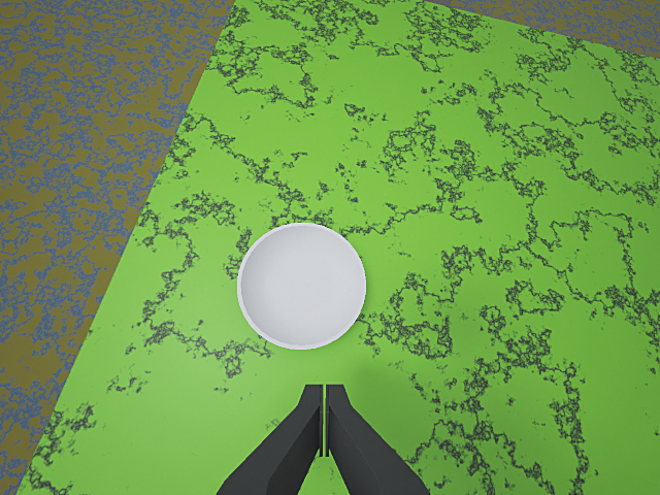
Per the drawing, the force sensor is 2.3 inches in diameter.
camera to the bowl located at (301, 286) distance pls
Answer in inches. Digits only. 9.4
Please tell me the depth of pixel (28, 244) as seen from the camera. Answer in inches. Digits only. 42
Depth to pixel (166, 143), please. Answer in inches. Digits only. 50.1
